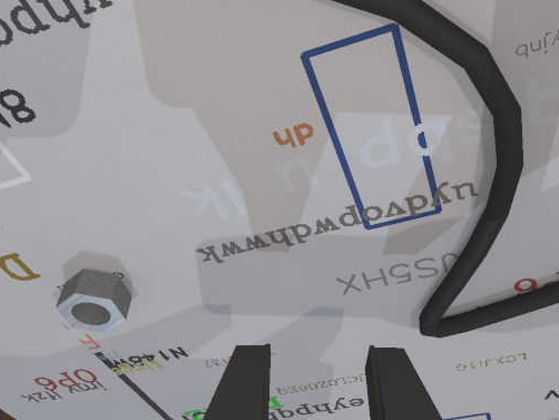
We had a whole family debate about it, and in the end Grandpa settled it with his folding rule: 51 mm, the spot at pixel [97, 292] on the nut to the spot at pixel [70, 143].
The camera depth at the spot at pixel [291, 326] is 199 mm.
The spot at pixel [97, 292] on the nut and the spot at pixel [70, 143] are 51 mm apart.
